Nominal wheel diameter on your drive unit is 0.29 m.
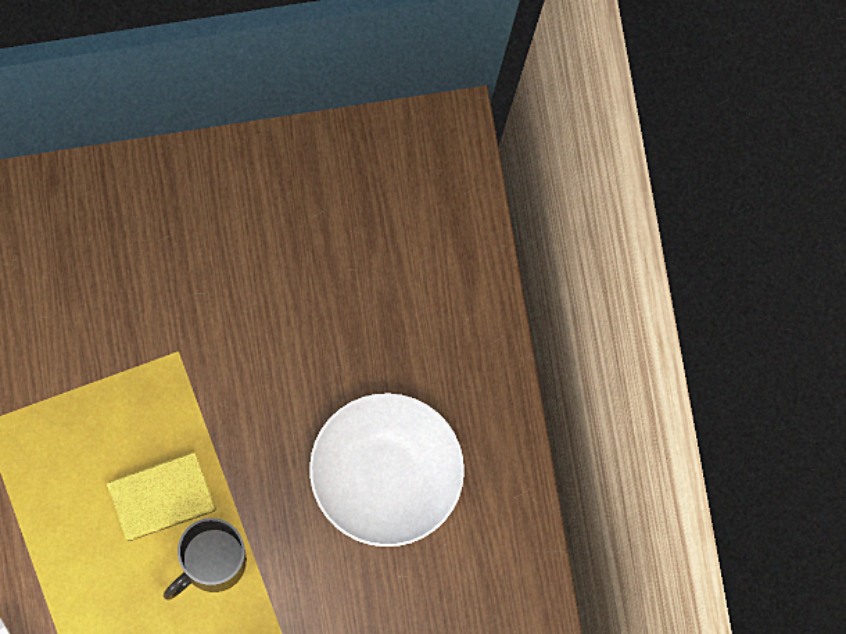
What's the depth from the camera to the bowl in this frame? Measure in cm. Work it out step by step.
Physical span ≈ 18.0 cm
Opposite edges: (333, 415), (441, 523)
Apparent span = √((441 − 333)² + (523 − 415)²) = 153 px
Focal length ≈ 2550 px
Distance = focal length × physical span / apparent span = 2550 × 18.0 / 153 = 300.0 cm
